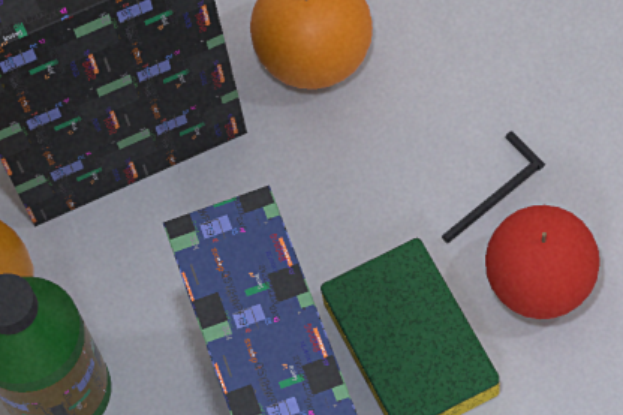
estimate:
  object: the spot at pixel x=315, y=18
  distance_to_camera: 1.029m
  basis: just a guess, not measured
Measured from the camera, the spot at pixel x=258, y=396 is 0.978m away.
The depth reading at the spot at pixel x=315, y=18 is 1.206m.
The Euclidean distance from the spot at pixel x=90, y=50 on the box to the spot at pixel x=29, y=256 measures 0.154m.
